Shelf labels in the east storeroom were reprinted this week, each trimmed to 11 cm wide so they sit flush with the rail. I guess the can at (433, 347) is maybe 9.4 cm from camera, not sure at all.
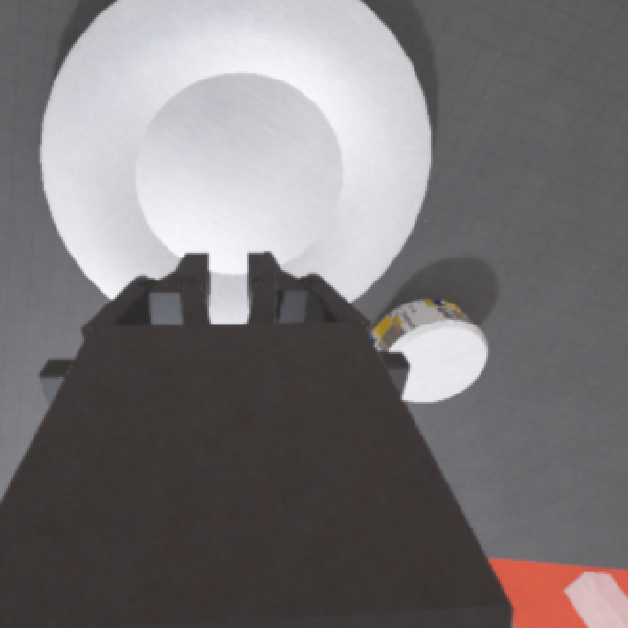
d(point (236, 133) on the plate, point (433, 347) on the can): 21.4 cm
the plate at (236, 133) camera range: 20.1 cm
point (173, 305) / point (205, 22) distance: 15.6 cm
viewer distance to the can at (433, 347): 31.1 cm
